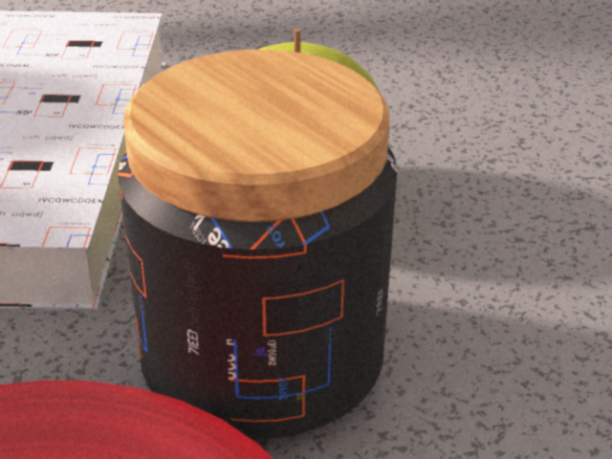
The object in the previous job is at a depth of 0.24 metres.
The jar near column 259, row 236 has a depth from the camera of 0.26 metres.
